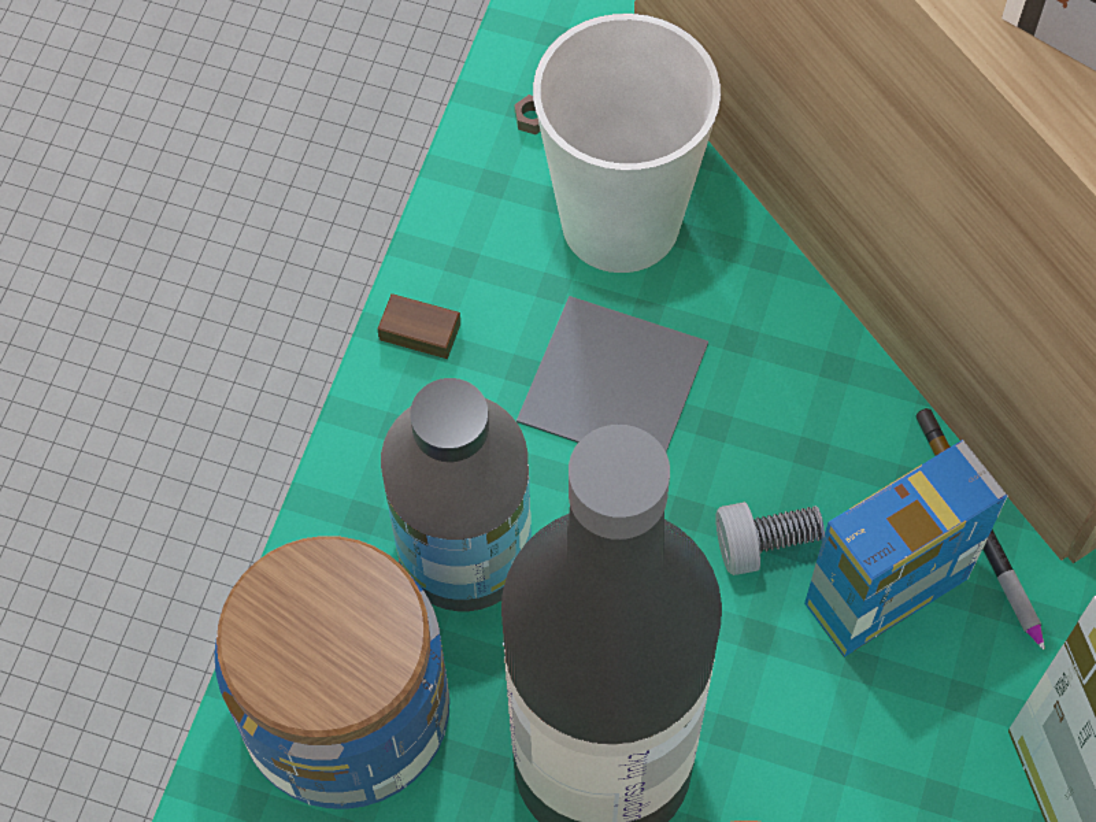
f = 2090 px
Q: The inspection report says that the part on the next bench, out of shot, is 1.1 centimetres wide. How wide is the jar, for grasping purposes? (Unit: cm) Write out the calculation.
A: Distance ≈ 82.0 cm
Edges: (233, 720), (436, 623)
Size in the image = sqrt((436 - 233)^2 + (720 - 623)^2) = 225 px
Real size = distance * size in the image / focal length = 82.0 * 225 / 2090 = 8.8 cm
